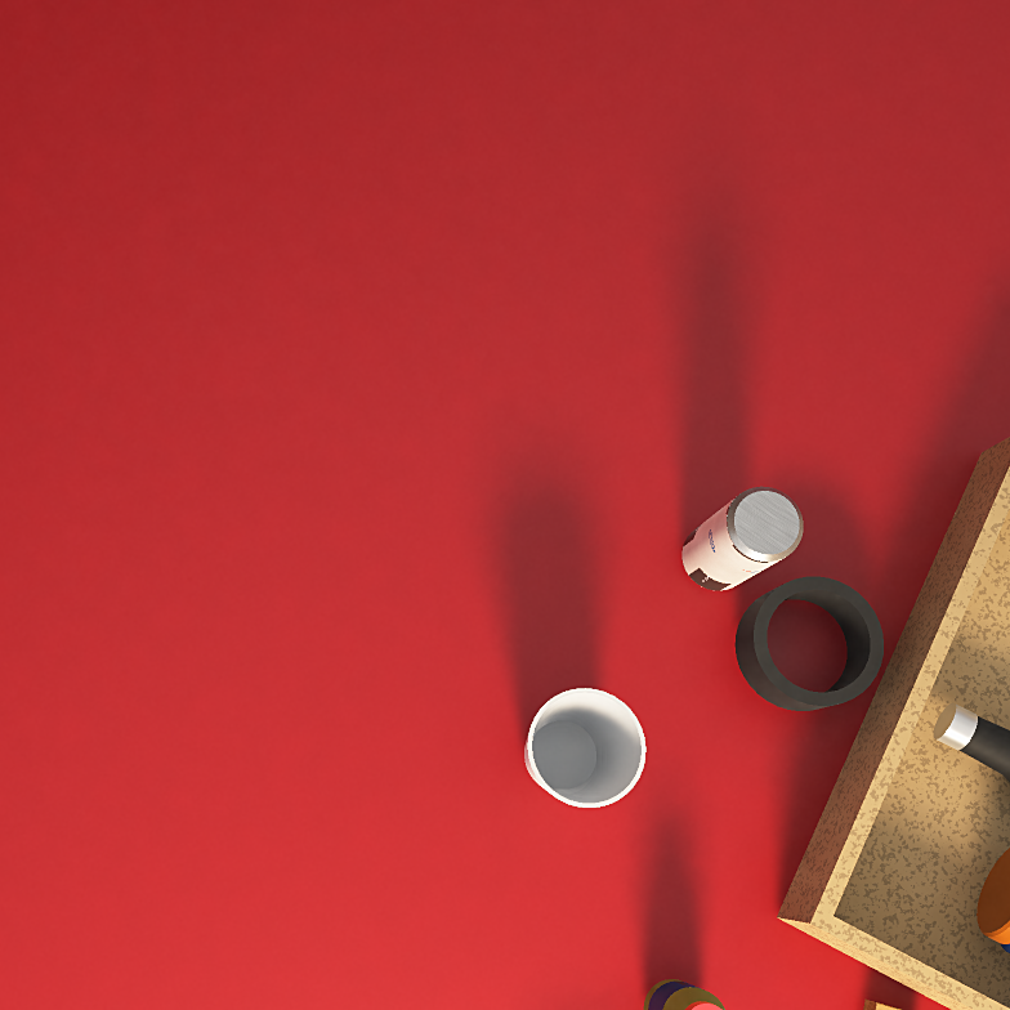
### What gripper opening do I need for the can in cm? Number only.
5

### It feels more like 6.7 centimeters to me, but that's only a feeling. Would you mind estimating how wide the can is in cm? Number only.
5

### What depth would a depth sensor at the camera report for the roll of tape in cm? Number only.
111.3

